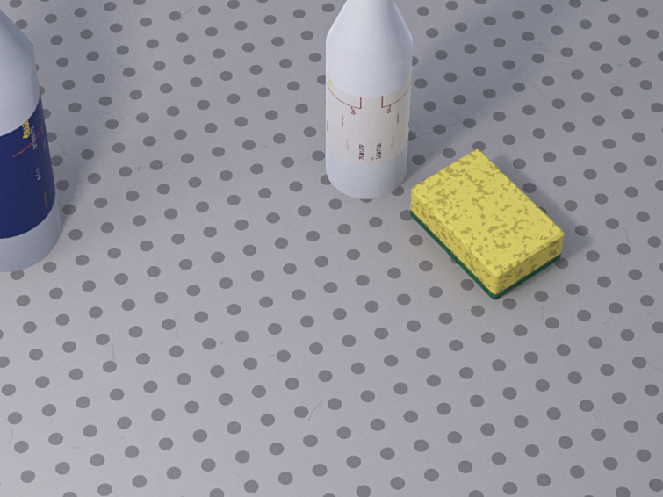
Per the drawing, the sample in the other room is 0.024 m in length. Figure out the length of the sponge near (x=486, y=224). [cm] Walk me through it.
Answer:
Depth ≈ 155.4 cm
Endpoints: (437, 173), (536, 273)
Apparent size = √((536 − 437)² + (273 − 173)²) = 141 px
Focal length ≈ 2180 px
Actual size = depth × apparent size / focal length = 155.4 × 141 / 2180 = 10.1 cm
